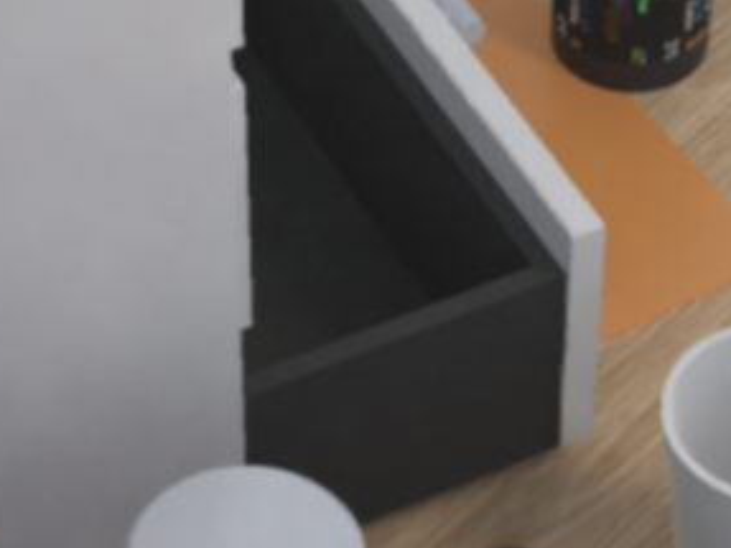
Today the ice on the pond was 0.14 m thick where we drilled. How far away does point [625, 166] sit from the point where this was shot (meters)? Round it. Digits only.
1.48
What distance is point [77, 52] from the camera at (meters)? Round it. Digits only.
1.11
